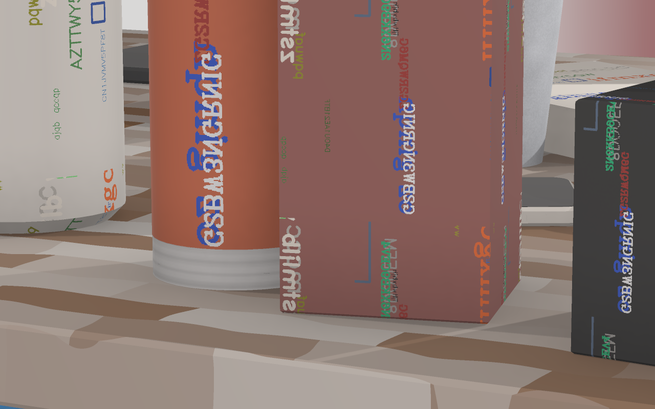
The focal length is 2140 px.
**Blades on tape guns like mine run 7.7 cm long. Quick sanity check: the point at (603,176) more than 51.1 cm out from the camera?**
yes

